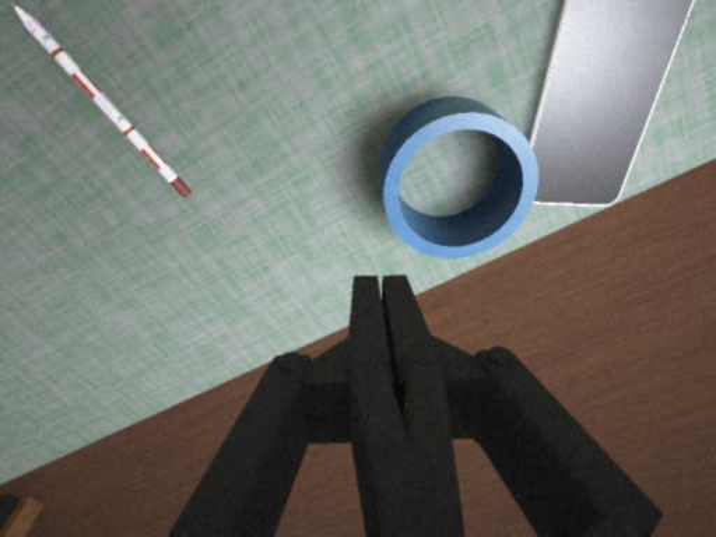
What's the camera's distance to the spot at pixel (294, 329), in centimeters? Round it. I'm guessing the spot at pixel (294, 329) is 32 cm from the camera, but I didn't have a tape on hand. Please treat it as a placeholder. 39 cm
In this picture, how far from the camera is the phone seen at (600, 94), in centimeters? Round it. 28 cm
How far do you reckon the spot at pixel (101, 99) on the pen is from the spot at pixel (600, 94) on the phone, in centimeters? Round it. 31 cm
